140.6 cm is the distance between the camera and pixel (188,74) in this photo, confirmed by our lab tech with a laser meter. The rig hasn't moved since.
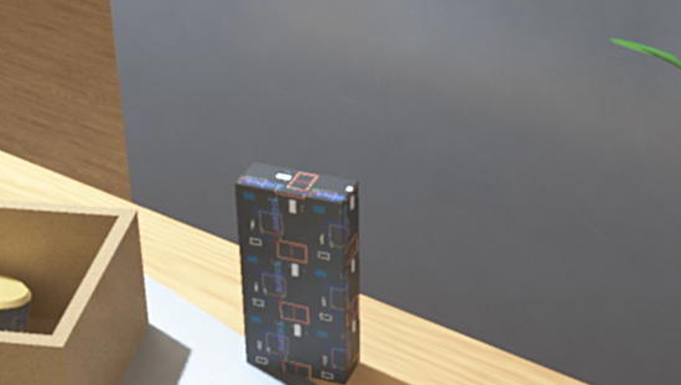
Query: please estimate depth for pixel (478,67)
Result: 118.6 cm
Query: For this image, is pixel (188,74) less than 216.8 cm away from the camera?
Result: Yes
